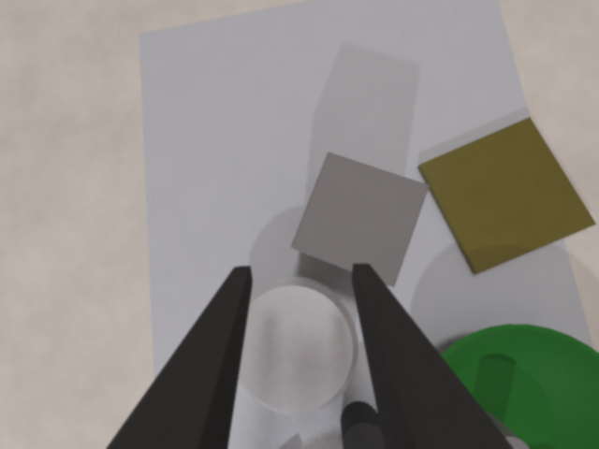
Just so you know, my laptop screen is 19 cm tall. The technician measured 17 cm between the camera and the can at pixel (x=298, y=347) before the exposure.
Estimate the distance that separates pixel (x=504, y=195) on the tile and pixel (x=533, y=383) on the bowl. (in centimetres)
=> 13 cm
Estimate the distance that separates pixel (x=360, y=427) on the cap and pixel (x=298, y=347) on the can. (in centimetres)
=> 6 cm
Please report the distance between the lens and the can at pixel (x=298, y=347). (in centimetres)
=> 17 cm
